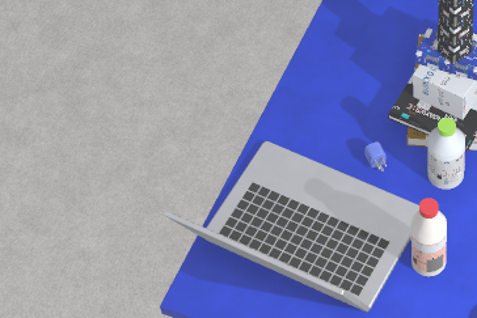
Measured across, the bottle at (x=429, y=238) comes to 0.05 m.
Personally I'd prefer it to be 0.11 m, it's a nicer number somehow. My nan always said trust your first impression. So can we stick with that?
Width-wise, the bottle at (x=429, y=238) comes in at 0.05 m.
